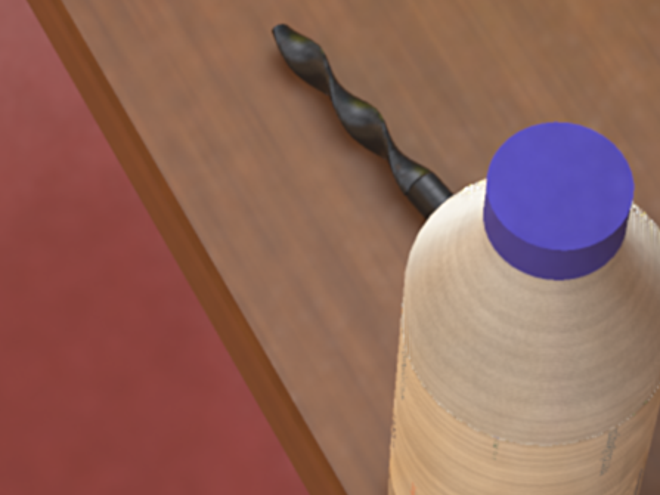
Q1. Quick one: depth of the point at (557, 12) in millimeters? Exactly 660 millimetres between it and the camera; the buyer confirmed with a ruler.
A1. 660 millimetres

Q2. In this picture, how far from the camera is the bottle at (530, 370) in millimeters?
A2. around 527 millimetres

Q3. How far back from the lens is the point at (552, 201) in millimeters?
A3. around 511 millimetres

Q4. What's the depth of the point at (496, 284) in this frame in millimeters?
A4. around 522 millimetres

